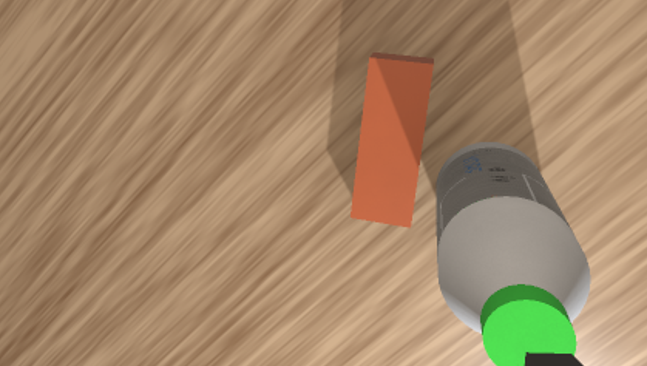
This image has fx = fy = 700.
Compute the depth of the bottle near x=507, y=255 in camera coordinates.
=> 29.3 centimetres.
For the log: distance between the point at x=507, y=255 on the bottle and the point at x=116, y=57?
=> 28.2 centimetres.
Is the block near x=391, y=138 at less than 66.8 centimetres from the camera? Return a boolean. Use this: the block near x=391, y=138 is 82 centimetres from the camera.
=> False.
